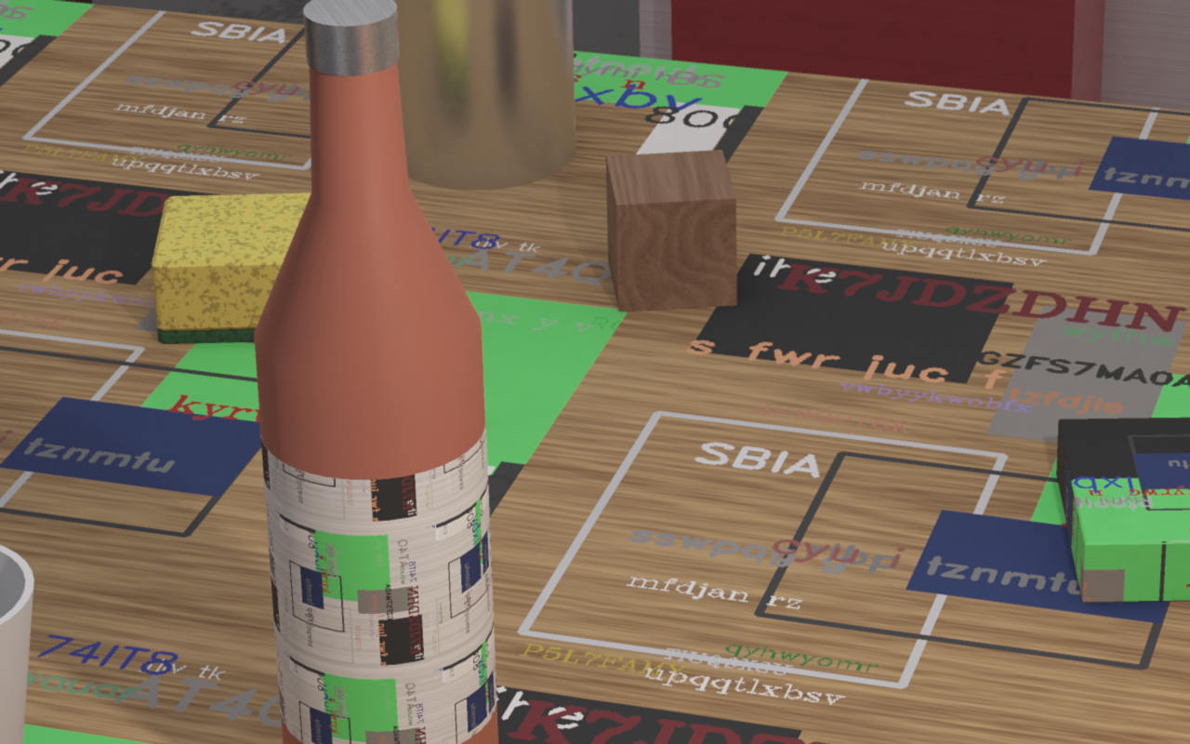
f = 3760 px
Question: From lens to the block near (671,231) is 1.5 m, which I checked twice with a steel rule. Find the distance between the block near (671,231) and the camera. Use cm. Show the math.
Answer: Depth ≈ 150.0 cm (your figure)
So the depth is 150.0 cm.
